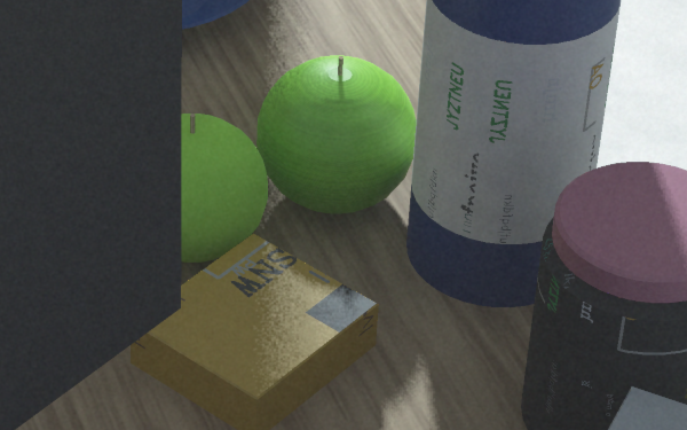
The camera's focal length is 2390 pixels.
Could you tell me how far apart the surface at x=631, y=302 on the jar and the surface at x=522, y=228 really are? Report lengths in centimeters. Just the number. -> 13.3
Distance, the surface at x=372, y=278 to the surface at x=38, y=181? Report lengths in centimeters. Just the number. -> 32.4
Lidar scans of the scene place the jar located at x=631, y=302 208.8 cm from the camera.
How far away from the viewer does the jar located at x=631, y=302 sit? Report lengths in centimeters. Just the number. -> 208.8
